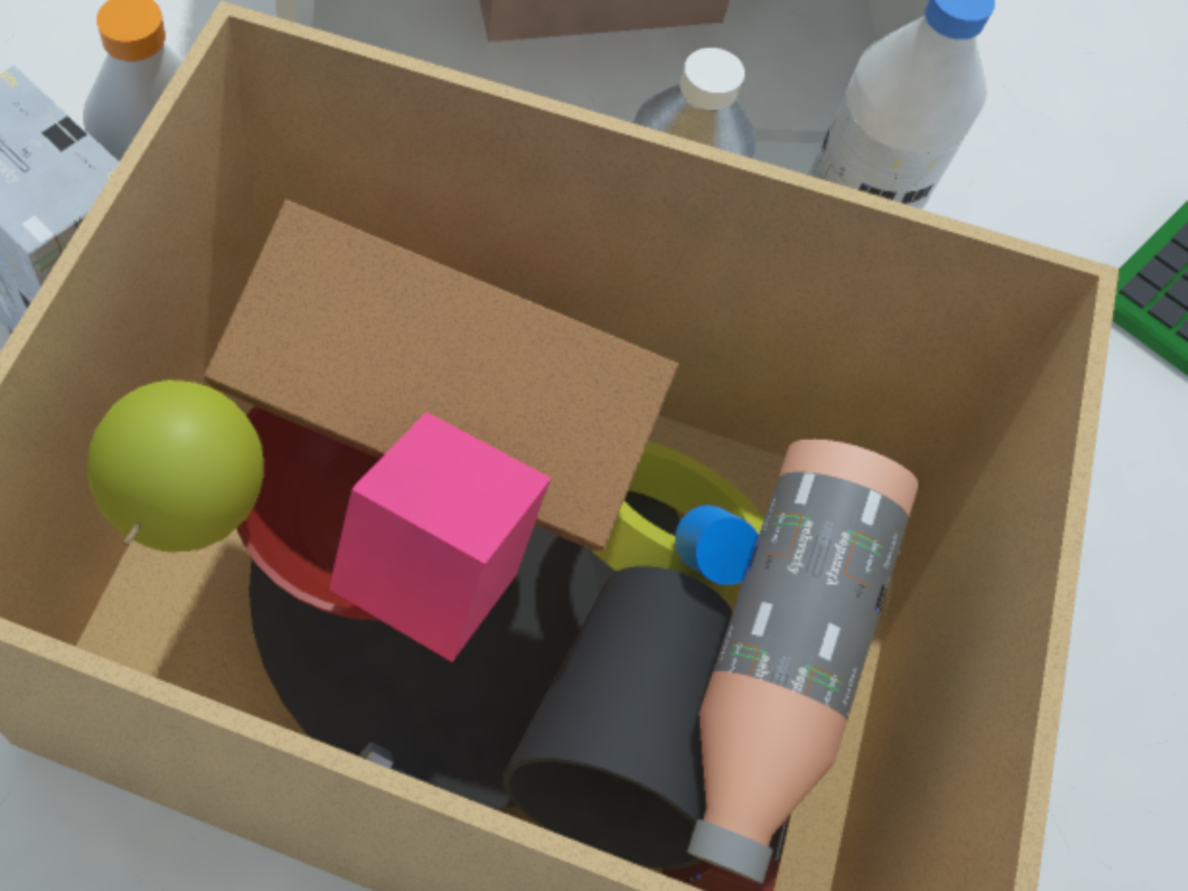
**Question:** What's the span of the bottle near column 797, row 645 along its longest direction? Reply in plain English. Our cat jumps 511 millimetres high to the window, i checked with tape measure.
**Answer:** around 173 millimetres

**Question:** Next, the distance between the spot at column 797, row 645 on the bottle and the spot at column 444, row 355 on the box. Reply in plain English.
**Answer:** I'd say 179 millimetres.

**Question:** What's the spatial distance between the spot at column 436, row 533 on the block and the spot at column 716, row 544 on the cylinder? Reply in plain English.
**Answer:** It comes to 162 millimetres.

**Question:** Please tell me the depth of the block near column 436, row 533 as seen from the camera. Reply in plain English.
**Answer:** It's roughly 464 millimetres from the lens.

